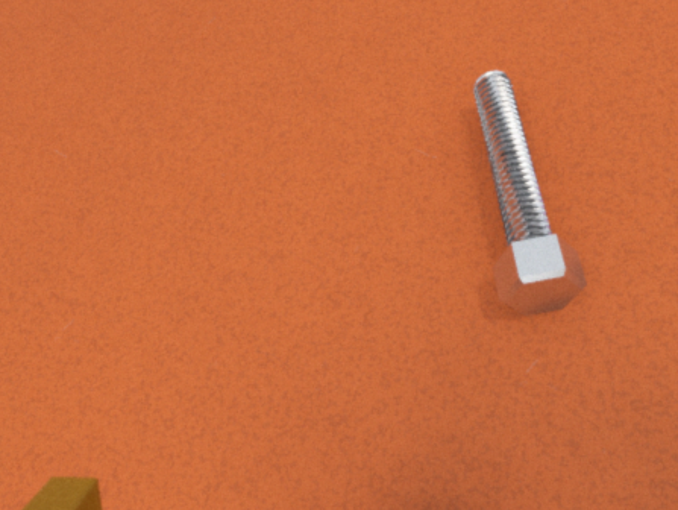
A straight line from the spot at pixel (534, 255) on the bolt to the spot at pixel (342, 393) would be 3.2 inches long.
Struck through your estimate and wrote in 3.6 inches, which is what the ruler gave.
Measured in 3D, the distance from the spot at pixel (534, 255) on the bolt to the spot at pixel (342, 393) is 3.6 inches.
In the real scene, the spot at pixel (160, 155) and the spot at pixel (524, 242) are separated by 8.4 inches, point to point.
